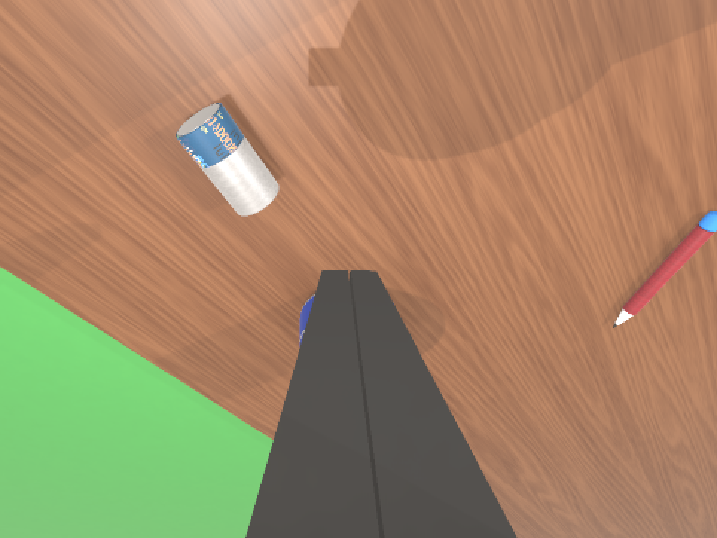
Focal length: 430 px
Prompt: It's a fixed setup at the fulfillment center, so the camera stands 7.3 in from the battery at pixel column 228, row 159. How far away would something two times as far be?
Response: 14.6 in

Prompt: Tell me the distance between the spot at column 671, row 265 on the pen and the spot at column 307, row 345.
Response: 10.9 in

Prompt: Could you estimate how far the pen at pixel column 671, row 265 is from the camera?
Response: 11.2 in

